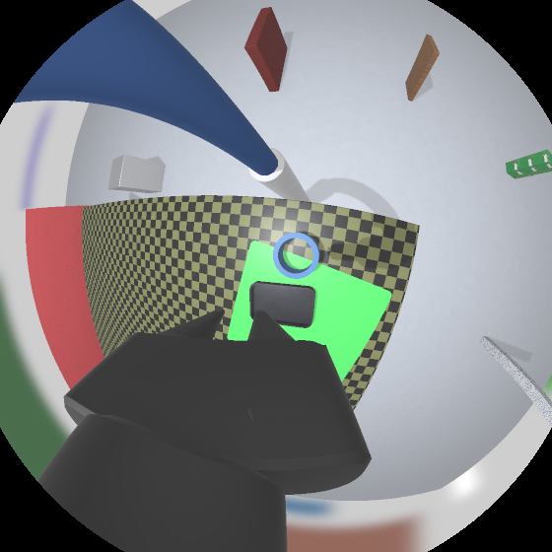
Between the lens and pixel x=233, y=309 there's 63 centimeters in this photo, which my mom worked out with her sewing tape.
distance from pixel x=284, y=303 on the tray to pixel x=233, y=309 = 18 centimeters
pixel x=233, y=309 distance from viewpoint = 63 centimeters
